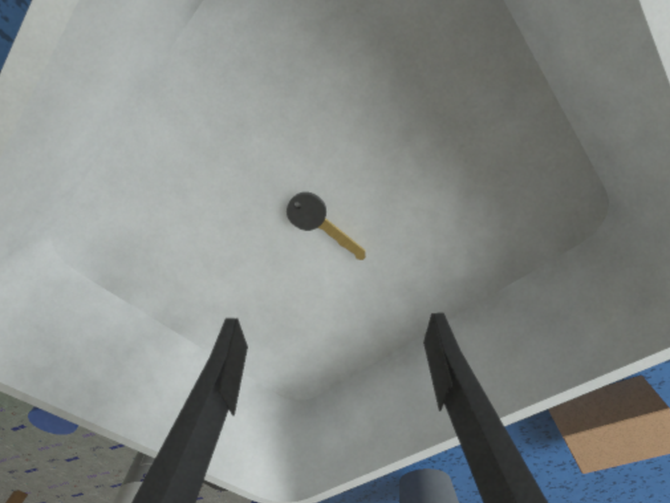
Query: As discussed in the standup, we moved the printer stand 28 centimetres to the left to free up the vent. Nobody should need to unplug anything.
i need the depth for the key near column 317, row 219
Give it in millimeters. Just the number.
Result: 191
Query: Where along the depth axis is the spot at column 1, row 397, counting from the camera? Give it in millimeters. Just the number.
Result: 1777
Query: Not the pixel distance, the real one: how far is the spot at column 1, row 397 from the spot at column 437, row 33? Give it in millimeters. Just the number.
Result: 2535
